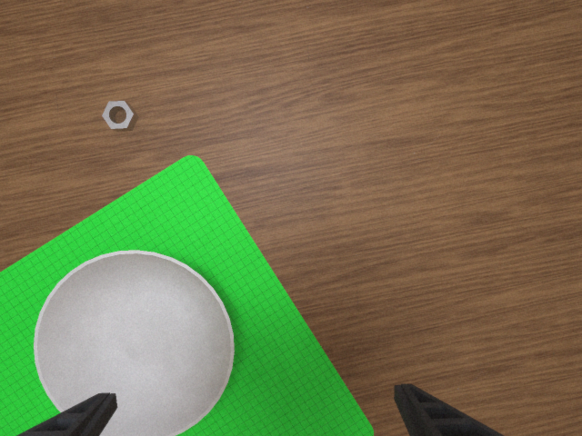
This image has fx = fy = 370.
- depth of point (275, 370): 38 centimeters
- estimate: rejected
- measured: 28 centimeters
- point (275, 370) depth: 28 centimeters
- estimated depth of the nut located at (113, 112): 26 centimeters
